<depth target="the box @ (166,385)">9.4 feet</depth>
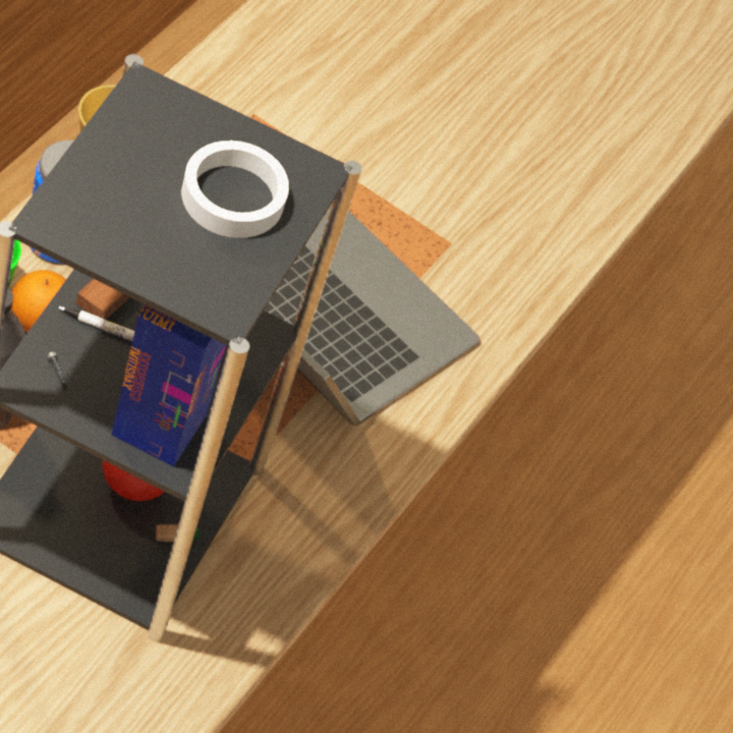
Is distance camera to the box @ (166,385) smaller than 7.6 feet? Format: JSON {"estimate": false}
